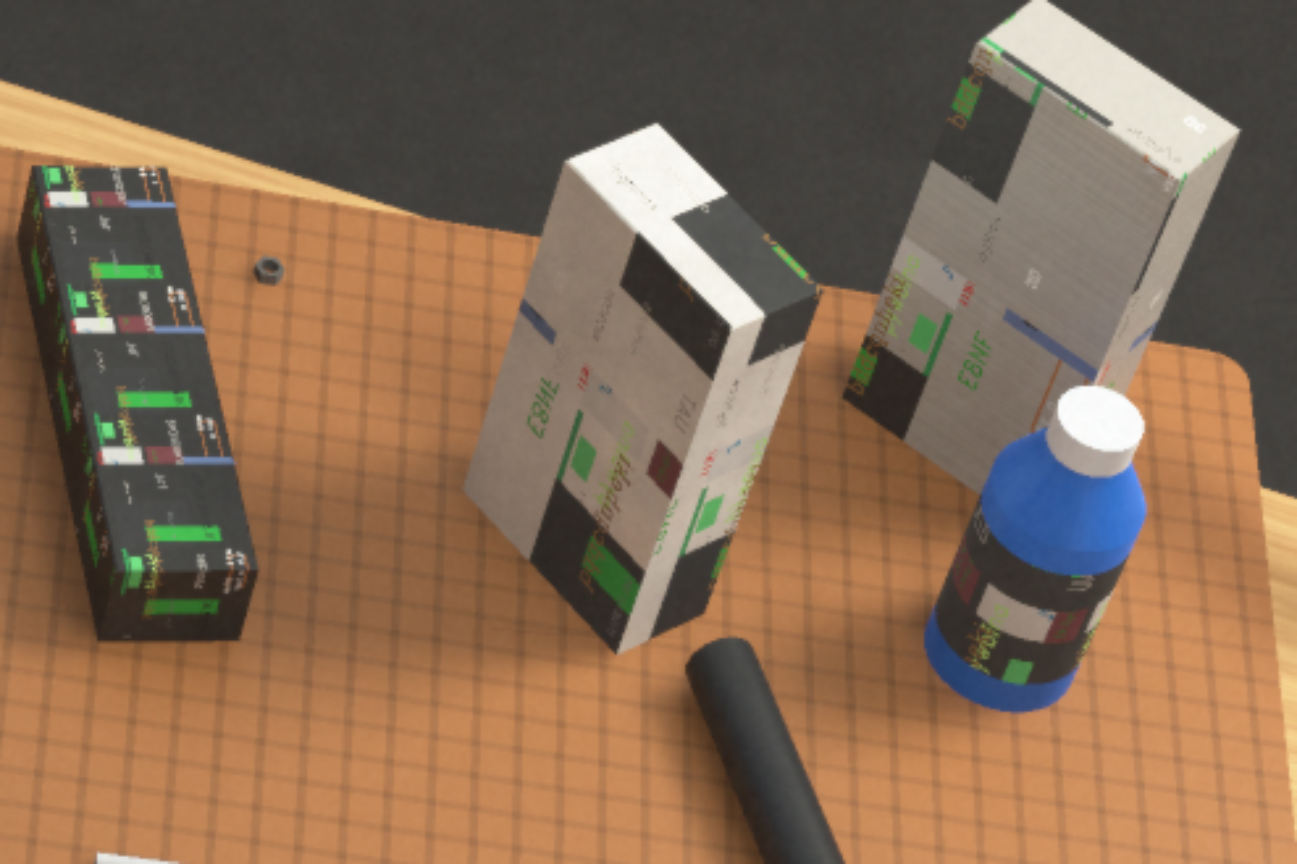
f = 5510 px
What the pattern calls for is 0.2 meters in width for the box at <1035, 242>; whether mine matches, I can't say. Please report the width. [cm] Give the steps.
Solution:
Distance from the camera ≈ 192.7 cm
Edges: (917, 205), (1161, 310)
Span in the image = √((1161 − 917)² + (310 − 205)²) = 266 px
Physical span = distance from the camera × span in the image / focal length = 192.7 × 266 / 5510 = 9.3 cm
